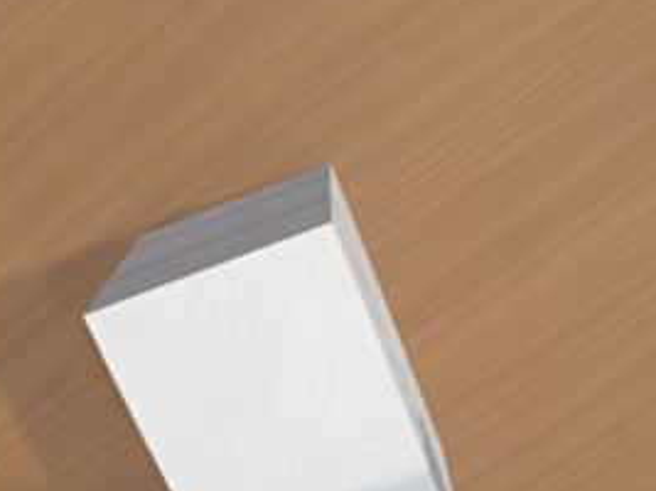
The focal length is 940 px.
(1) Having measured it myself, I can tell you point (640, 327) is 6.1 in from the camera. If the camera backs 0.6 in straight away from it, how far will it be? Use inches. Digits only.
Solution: 6.7
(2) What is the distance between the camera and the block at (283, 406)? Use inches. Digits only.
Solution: 4.6
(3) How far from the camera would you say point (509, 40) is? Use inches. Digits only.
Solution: 5.6
